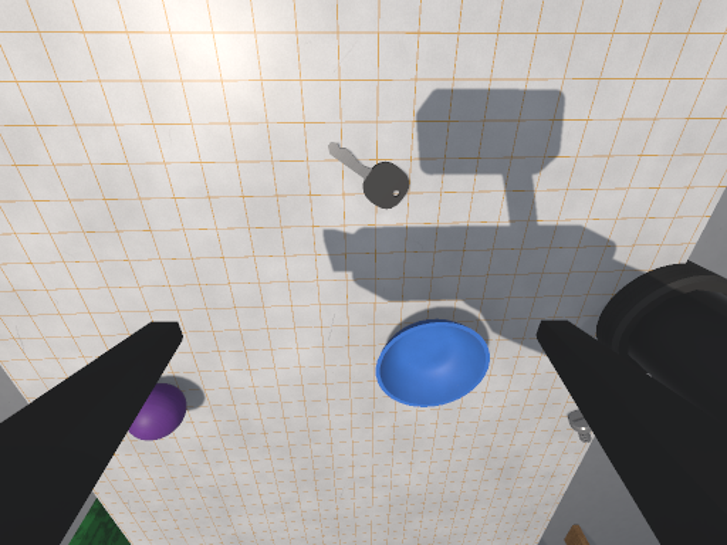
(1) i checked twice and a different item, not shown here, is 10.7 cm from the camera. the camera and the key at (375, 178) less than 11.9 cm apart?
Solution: No
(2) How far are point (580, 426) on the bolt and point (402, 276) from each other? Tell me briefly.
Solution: 22.4 cm
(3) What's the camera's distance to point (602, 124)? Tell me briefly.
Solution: 18.5 cm, roughly.
